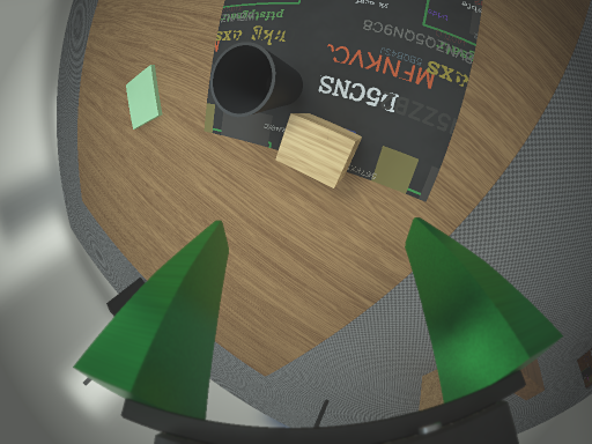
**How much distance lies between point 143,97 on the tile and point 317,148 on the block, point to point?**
The direct distance between point 143,97 on the tile and point 317,148 on the block works out to 13.5 in.

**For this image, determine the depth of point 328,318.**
The camera sees point 328,318 at a depth of 14.8 in.

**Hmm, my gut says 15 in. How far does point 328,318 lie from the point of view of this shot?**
Measured from the camera, point 328,318 is 14.8 in away.

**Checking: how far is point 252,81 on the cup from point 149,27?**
As the crow flies, point 252,81 on the cup to point 149,27 is 11.4 in.

